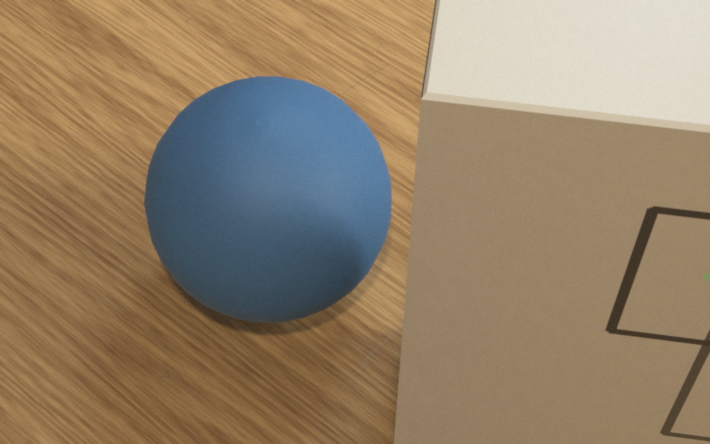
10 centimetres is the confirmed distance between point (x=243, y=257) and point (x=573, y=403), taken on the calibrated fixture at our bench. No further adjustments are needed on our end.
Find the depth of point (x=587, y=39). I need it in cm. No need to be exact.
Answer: 20 centimetres.
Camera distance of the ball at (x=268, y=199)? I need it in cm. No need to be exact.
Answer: 33 centimetres.
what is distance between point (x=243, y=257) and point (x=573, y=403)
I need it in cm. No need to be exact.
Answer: 10 centimetres.
